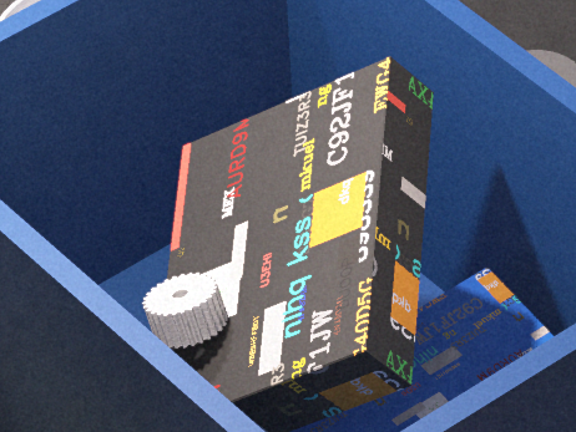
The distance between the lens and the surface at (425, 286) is 2.4 metres.
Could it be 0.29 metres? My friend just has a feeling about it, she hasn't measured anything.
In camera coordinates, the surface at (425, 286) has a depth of 2.4 metres.
